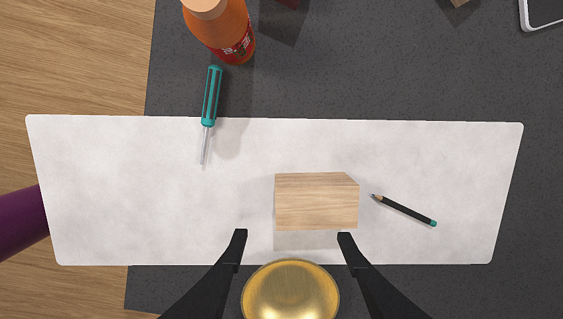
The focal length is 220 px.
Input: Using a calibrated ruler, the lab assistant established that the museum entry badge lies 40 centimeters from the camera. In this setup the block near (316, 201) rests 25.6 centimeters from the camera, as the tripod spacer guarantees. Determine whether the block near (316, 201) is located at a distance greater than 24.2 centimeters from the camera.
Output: Yep
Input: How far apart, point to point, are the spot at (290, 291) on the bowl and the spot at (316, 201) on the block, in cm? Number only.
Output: 18.1
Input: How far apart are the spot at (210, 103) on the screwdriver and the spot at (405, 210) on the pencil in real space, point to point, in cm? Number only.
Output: 30.1
